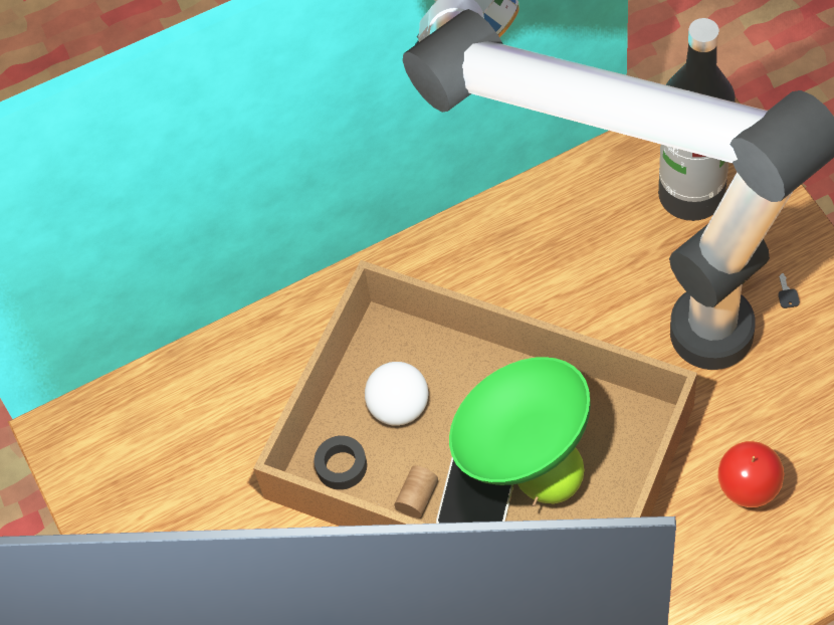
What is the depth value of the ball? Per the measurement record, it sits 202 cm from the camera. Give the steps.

Depth ≈ 202.0 cm (as stated)
There's nothing to calculate: the depth is 202.0 cm.
